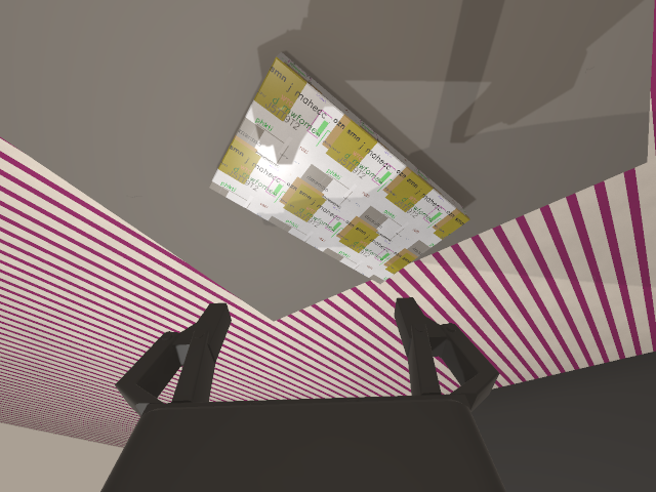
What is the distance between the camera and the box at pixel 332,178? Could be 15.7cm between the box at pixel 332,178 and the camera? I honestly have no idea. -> approximately 21.2cm
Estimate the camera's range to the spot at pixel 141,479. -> approximately 7.6cm
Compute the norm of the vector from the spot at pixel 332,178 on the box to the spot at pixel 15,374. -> approximately 75.4cm
